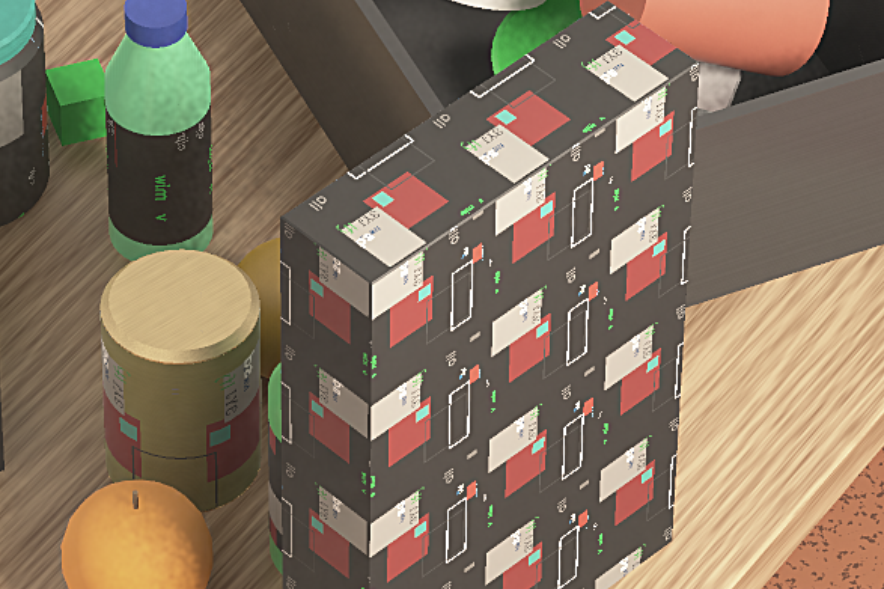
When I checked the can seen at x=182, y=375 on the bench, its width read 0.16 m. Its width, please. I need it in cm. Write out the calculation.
Actual size: about 16.0 cm (your figure)
So the width is 16.0 cm.
